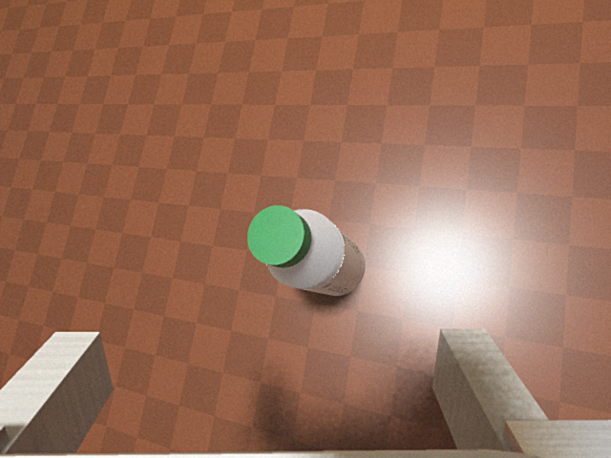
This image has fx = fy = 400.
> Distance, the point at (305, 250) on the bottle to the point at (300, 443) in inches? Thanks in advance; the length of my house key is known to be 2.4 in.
around 7.1 in
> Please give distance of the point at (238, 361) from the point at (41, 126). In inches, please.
around 14.2 in
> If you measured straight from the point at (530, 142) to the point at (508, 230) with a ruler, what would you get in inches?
around 2.7 in
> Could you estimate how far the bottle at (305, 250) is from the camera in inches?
around 7.8 in
